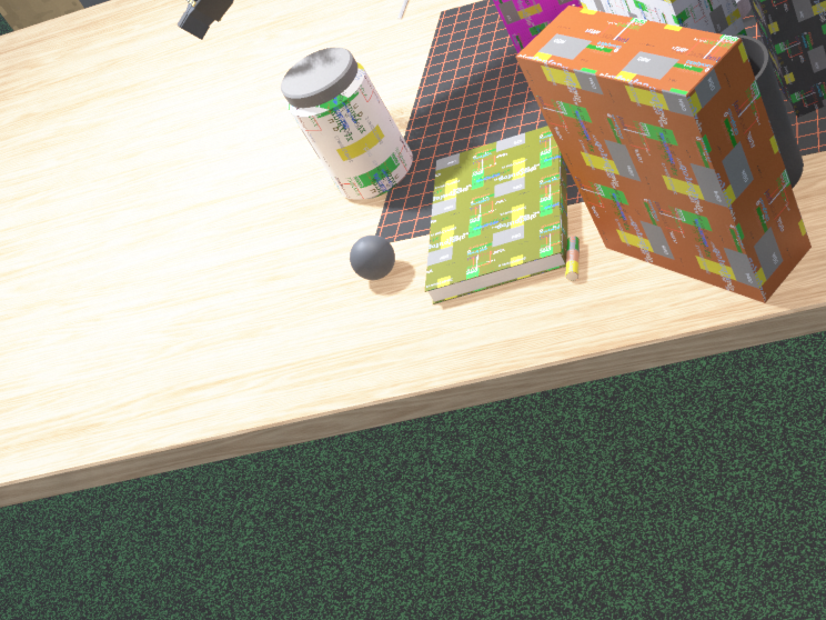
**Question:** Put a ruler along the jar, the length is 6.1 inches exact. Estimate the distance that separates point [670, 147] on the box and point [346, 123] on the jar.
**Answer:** 16.9 inches.

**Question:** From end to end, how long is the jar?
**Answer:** 6.1 inches.

